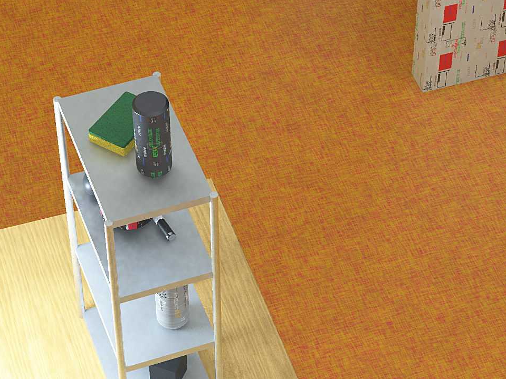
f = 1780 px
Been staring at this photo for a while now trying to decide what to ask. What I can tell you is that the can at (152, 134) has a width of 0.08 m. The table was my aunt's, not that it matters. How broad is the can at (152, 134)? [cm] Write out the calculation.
True size = 8.0 cm (as stated)
So the width is 8.0 cm.
